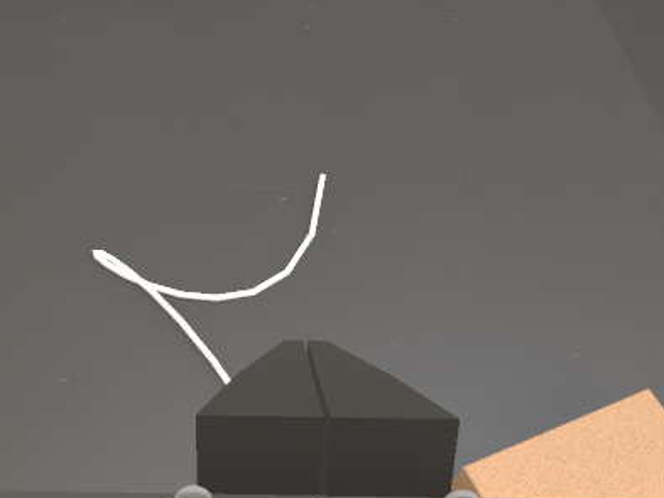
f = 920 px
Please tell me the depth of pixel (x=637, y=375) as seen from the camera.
Around 0.511 m.
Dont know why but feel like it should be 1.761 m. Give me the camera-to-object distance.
Maybe 0.511 m.
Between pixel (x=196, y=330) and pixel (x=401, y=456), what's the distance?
I'd say 0.365 m.
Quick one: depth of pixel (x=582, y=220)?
It's roughly 0.571 m from the lens.
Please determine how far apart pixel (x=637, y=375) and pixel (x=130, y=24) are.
My estimate is 0.378 m.
